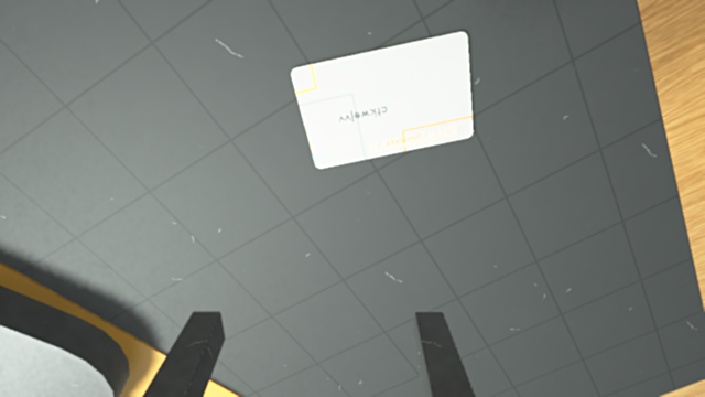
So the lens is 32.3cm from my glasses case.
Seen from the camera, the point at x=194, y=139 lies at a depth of 21.2cm.
